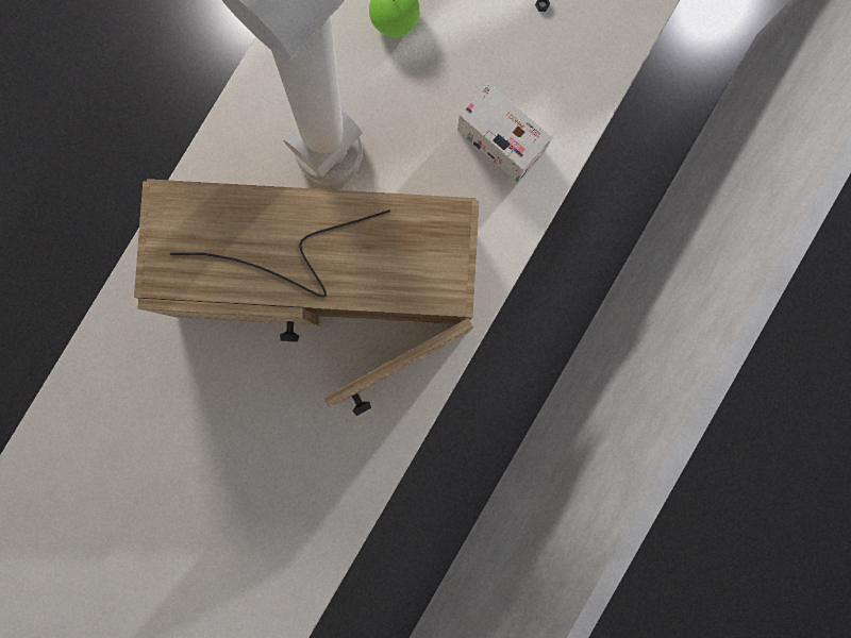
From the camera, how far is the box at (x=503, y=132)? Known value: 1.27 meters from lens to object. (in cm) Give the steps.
Distance from the camera = 127.0 cm (from the question)
So the depth is 127.0 cm.
